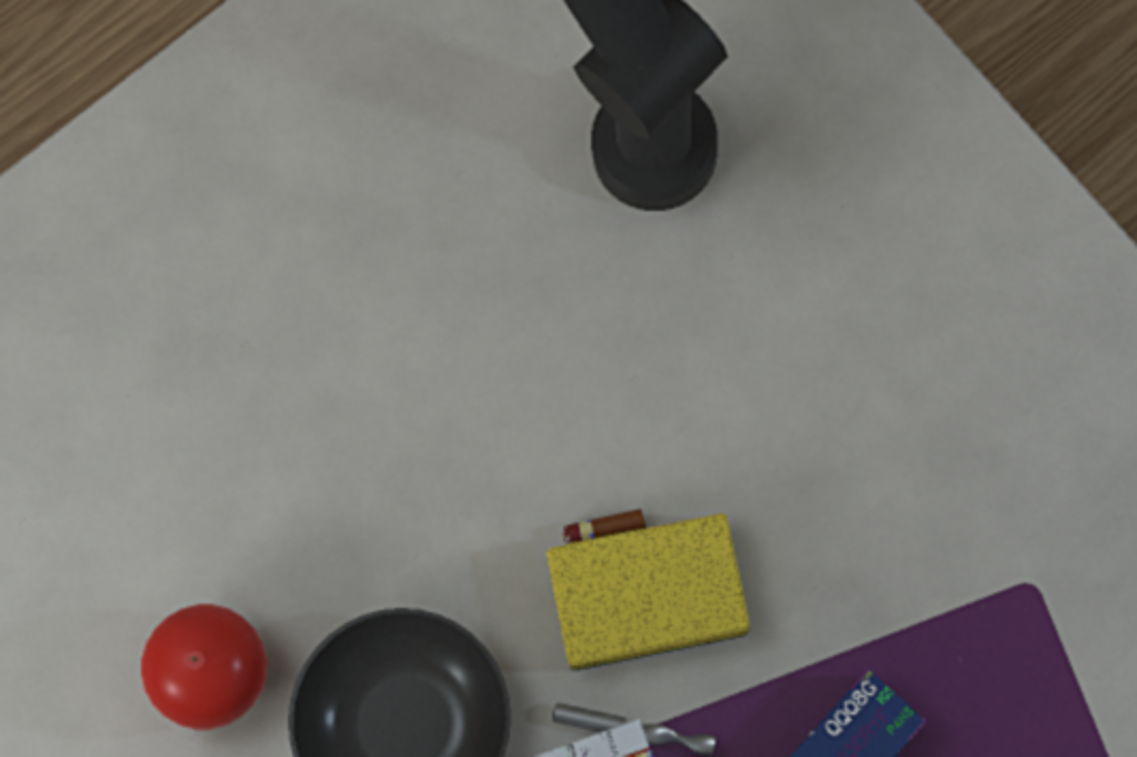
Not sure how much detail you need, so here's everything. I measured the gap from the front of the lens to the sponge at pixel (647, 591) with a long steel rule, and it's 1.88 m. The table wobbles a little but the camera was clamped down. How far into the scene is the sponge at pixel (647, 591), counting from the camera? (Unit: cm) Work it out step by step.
Distance from the camera ≈ 188.0 cm, as given
So the depth is 188.0 cm.
